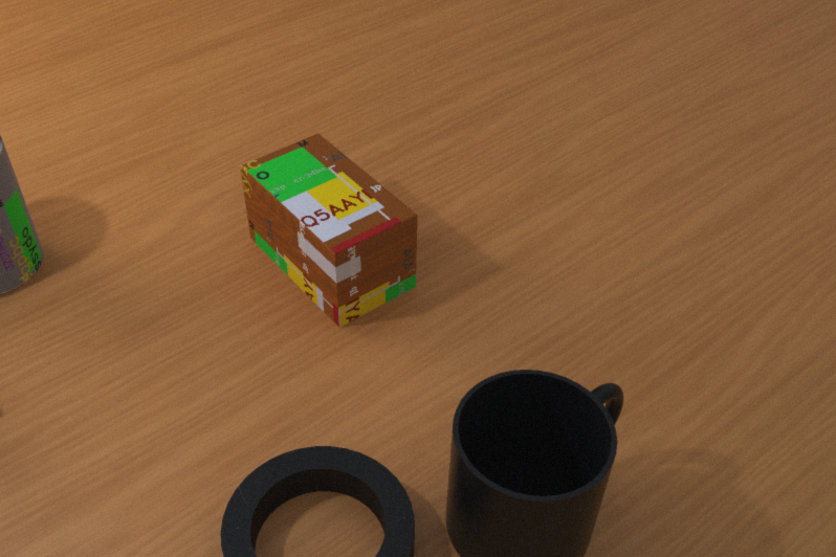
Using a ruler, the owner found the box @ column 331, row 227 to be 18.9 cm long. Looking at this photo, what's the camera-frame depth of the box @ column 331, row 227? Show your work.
True span ≈ 18.9 cm (given)
Edges: (263, 156), (401, 293)
Span in the image = √((401 - 263)² + (293 - 156)²) = 194 px
Focal length ≈ 910 px
Depth = focal length × true span / span in the image = 910 × 18.9 / 194 = 88.7 cm
